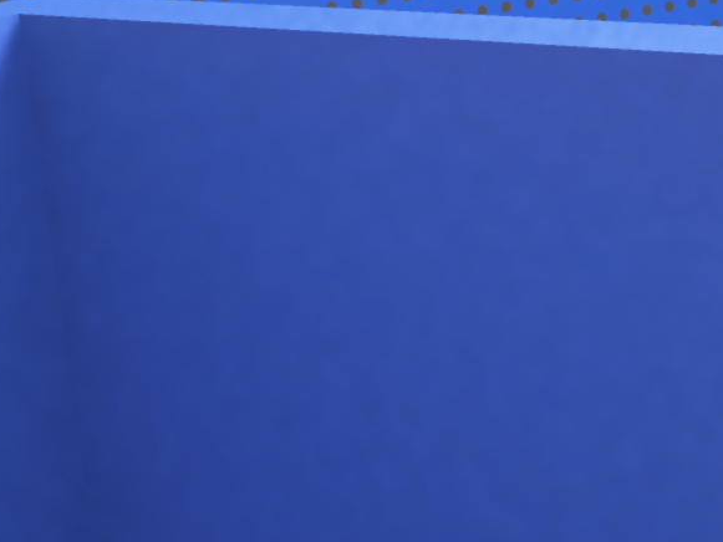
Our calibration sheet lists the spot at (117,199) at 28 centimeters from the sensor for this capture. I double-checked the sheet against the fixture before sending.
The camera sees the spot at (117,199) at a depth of 28 centimeters.
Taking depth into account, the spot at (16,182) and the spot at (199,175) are 2.8 centimeters apart.
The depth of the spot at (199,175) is 26.8 centimeters.
